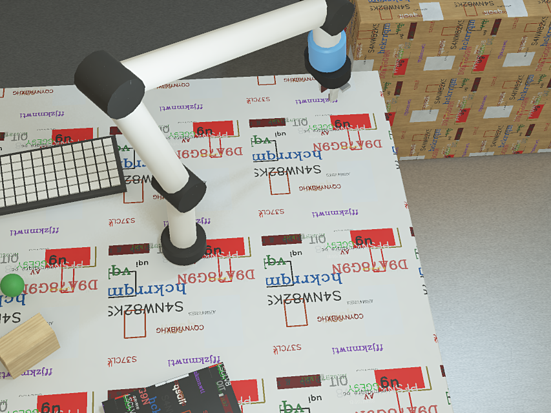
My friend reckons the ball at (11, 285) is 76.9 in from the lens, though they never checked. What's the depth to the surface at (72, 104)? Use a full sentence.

The surface at (72, 104) has a depth from the camera of 67.5 in.

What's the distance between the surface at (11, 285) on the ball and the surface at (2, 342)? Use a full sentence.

The surface at (11, 285) on the ball and the surface at (2, 342) are 4.7 in apart.

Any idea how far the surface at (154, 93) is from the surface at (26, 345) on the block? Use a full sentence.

The Euclidean distance from the surface at (26, 345) on the block to the surface at (154, 93) measures 23.8 in.

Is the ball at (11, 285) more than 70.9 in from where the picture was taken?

No.

